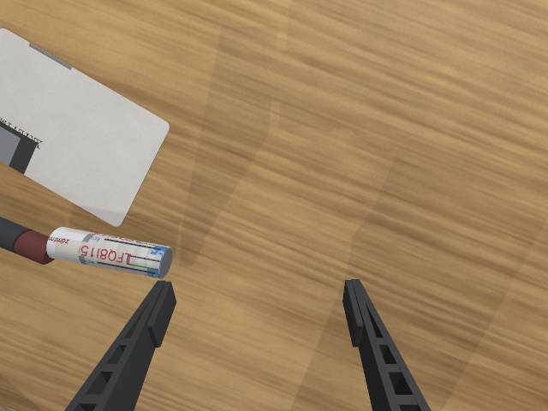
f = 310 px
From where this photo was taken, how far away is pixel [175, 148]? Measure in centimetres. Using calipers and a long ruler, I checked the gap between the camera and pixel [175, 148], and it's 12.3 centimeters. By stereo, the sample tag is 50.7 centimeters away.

12.3 centimeters.

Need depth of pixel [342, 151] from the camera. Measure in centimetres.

11.9 centimeters.

